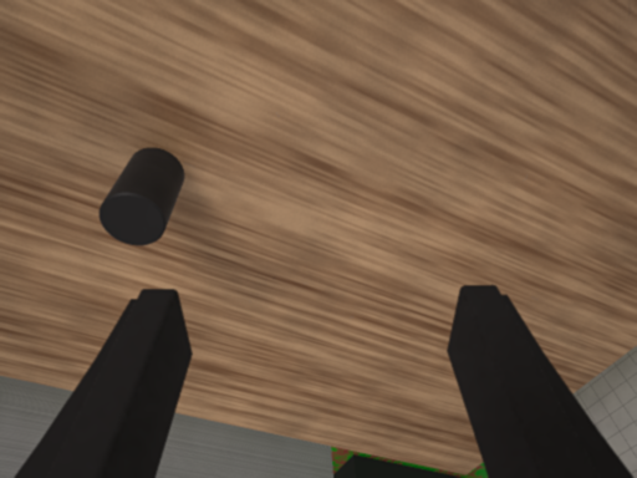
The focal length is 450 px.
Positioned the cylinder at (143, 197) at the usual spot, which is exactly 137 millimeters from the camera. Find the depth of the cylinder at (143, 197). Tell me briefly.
It's 137 millimeters away.
